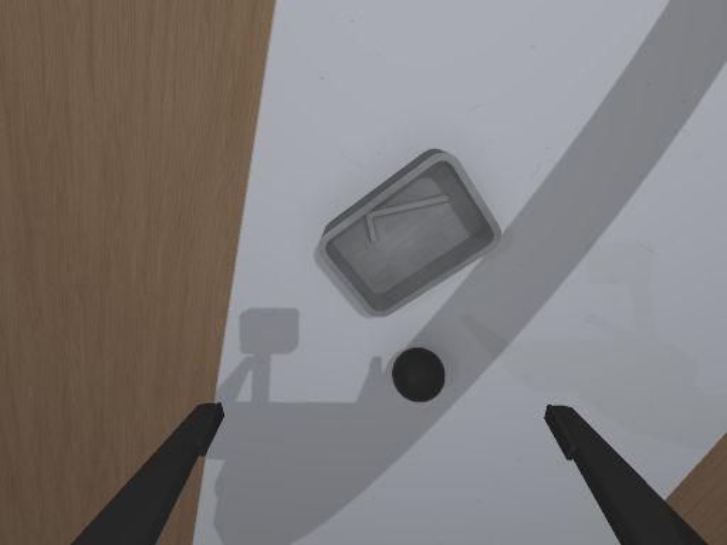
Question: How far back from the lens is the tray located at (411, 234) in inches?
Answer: 14

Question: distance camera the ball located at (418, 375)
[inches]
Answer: 14

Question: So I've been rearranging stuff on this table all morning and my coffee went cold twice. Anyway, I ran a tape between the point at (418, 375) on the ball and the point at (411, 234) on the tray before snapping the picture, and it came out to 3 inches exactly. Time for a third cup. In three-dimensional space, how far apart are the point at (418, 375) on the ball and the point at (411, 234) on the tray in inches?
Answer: 3

